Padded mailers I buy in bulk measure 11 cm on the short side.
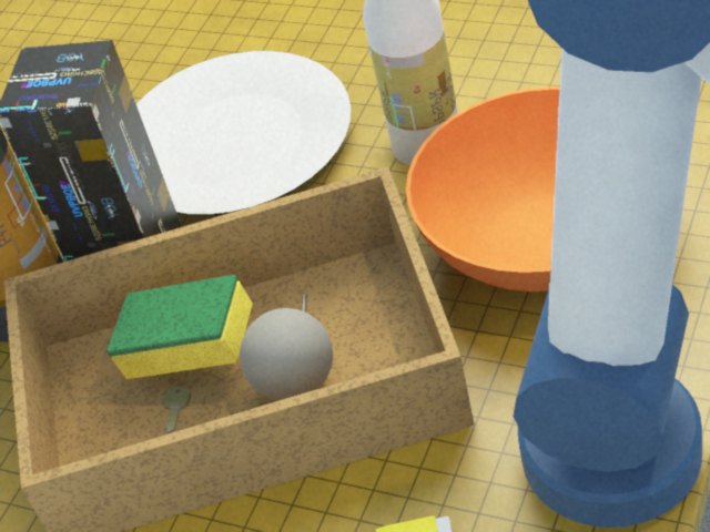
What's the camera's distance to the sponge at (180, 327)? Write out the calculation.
Actual size ≈ 6.6 cm
Edge pixels: (172, 285), (186, 370)
Size in the image = √((186 - 172)² + (370 - 285)²) = 86 px
Focal length ≈ 1480 px
Distance = focal length · actual size / size in the image = 1480 · 6.6 / 86 = 113.6 cm
